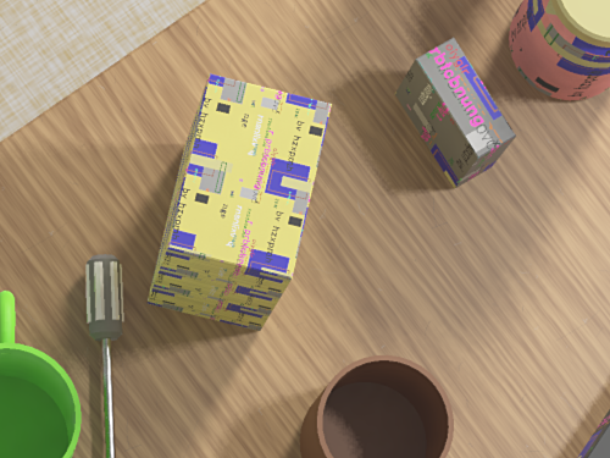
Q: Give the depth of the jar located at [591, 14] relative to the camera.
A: roughly 5.4 feet
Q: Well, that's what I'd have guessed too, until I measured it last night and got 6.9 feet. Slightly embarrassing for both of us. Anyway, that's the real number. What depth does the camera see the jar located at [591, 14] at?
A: 6.9 feet
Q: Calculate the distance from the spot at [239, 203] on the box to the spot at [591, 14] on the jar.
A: roughly 1 foot
